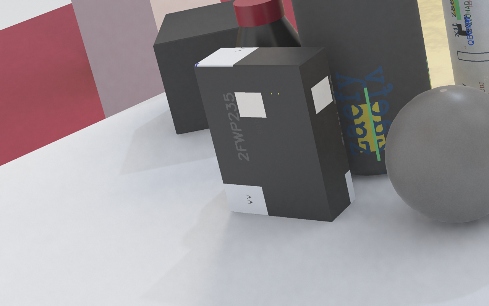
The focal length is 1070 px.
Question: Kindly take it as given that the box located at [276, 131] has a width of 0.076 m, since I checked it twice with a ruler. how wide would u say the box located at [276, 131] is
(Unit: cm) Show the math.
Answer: Physical size = 7.6 cm (your figure)
So the width is 7.6 cm.
